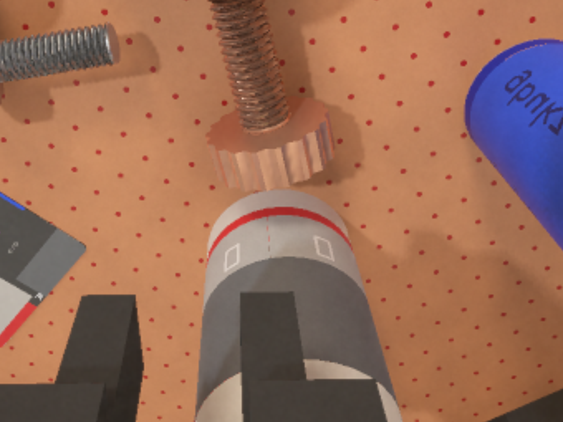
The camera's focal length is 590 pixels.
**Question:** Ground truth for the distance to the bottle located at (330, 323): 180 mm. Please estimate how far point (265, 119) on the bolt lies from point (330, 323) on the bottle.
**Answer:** 68 mm

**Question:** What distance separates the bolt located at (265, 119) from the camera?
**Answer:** 195 mm

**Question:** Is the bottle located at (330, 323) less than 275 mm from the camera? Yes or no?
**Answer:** Yes

